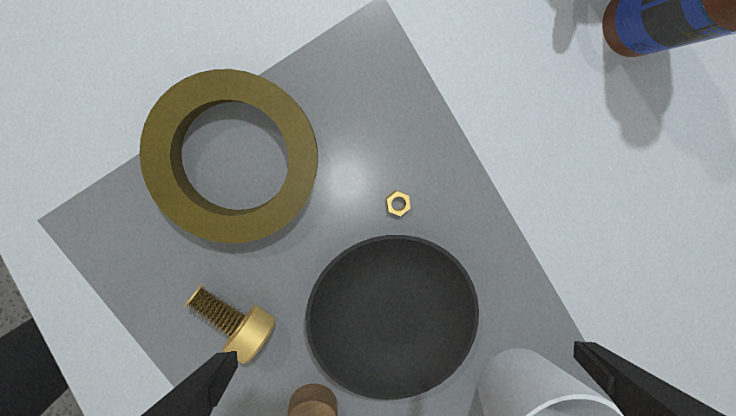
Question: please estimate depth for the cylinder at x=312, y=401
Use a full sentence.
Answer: The camera is separated from the cylinder at x=312, y=401 by 13 inches.

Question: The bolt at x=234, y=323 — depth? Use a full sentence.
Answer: The z-distance from the camera to the bolt at x=234, y=323 is 12 inches.

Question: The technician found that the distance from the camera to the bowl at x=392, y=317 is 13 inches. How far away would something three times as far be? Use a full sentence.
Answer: That would be 39 inches.

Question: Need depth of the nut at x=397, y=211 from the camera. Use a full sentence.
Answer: The depth of the nut at x=397, y=211 is 12 inches.

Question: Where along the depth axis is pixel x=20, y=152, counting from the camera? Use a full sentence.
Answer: The camera sees pixel x=20, y=152 at a depth of 12 inches.

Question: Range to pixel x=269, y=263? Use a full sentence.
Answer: In camera coordinates, pixel x=269, y=263 has a depth of 13 inches.

